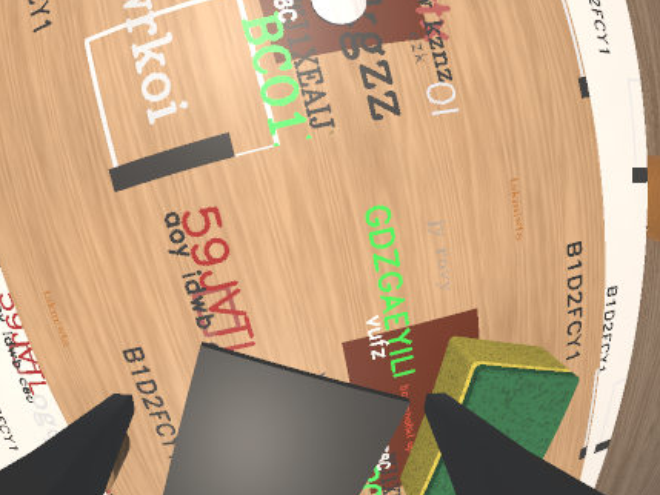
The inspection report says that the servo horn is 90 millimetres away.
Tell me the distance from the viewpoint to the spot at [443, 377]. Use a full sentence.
In camera coordinates, the spot at [443, 377] has a depth of 181 millimetres.

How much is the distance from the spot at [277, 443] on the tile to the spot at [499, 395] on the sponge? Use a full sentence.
A straight line from the spot at [277, 443] on the tile to the spot at [499, 395] on the sponge would be 102 millimetres long.

